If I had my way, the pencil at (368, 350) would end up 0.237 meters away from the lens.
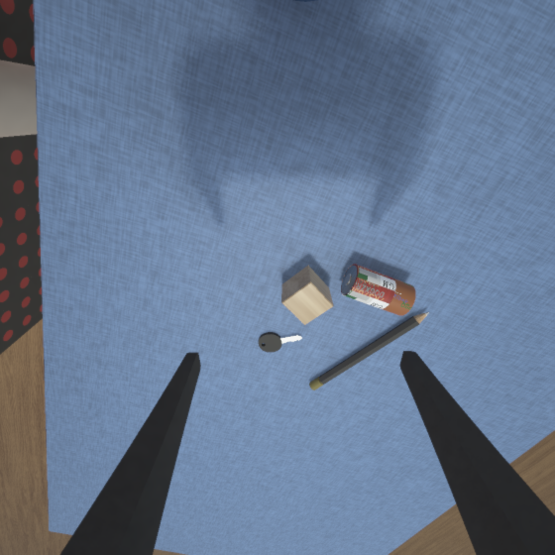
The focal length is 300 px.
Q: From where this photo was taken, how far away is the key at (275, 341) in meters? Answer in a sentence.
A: Its depth is about 0.272 meters.
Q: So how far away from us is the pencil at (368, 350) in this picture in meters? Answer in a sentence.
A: I'd estimate 0.269 meters.
